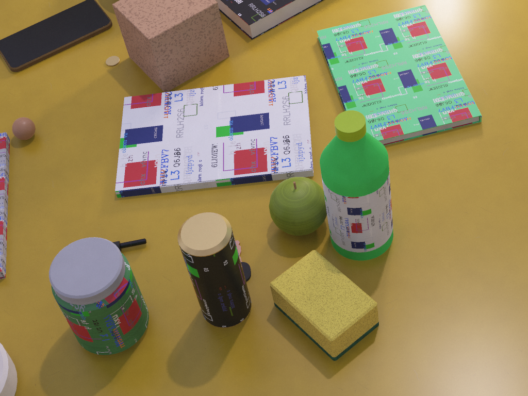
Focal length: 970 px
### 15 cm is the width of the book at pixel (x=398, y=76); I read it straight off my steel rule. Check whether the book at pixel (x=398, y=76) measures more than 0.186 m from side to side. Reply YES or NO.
NO.

